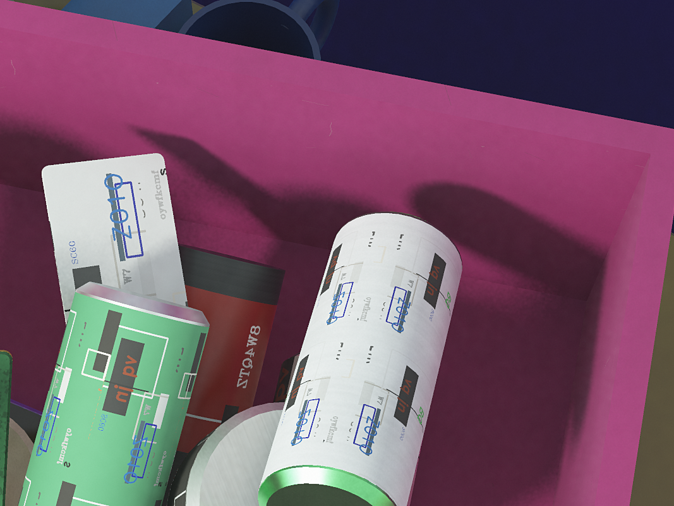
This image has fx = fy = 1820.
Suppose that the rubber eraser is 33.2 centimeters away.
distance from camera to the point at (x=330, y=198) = 79.4 centimeters
